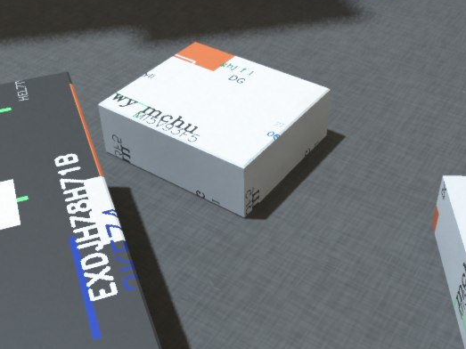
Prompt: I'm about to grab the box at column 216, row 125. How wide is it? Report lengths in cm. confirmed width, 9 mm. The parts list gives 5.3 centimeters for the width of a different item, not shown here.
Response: That 9 mm doesn't fit this picture. I'd estimate 9 centimeters.

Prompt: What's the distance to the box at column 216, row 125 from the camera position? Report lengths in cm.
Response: 29.9 centimeters.

